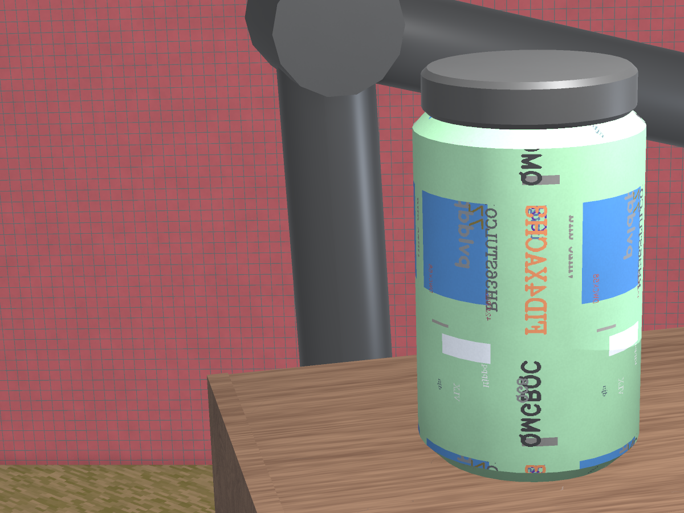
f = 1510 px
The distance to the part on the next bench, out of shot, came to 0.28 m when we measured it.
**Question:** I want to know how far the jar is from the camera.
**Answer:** 0.478 m

